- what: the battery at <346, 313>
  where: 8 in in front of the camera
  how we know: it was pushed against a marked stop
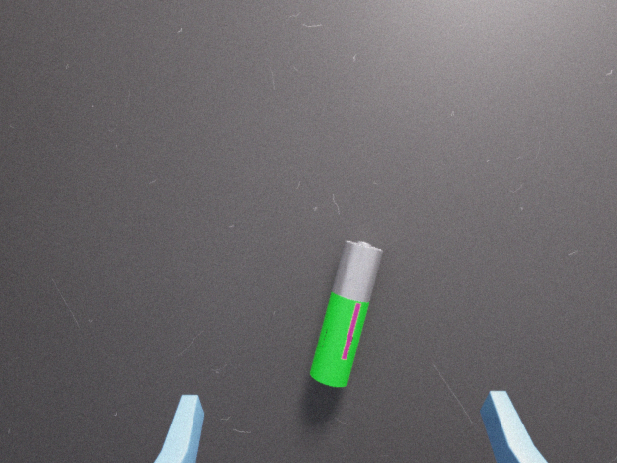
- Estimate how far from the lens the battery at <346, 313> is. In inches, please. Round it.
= 8
